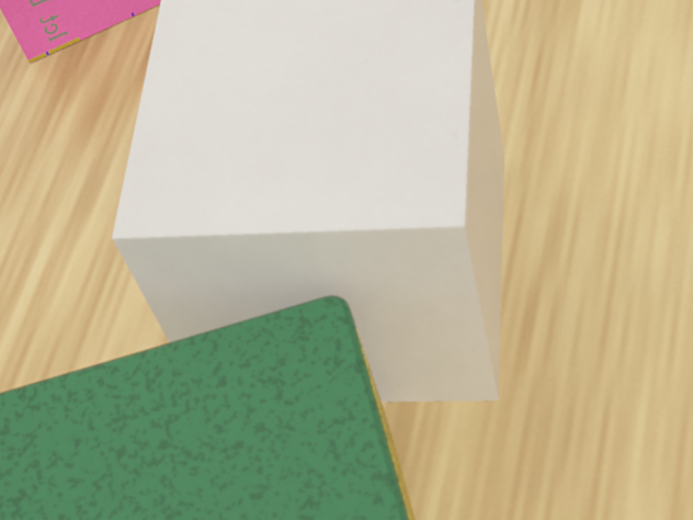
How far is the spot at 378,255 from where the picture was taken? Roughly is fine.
21 centimeters
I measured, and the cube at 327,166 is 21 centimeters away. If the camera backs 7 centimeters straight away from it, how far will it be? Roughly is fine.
28 centimeters
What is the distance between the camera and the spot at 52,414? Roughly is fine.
21 centimeters
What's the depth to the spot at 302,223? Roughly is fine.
21 centimeters
